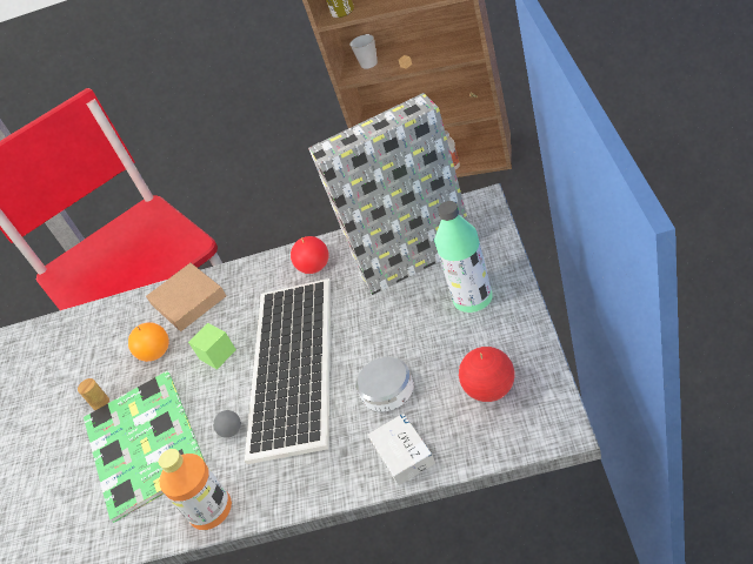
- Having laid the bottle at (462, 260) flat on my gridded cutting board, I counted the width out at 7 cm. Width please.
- 7 cm
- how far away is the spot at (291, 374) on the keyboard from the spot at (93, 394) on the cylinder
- 40 cm
